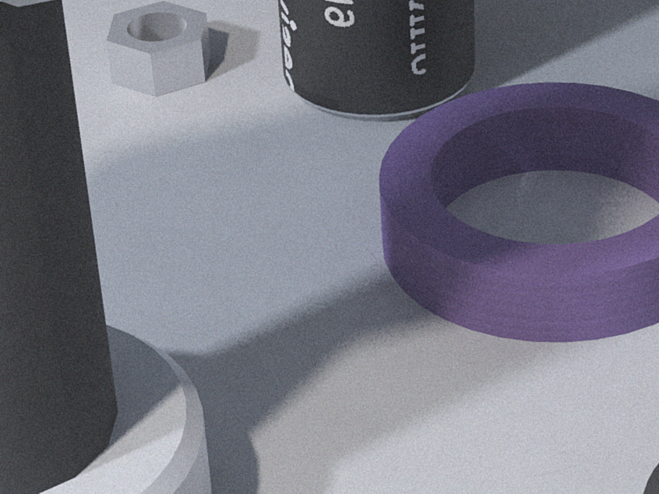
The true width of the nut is 3.4 cm.
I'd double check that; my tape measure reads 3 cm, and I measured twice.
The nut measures 3 cm across.
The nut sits 67.2 cm from the camera.
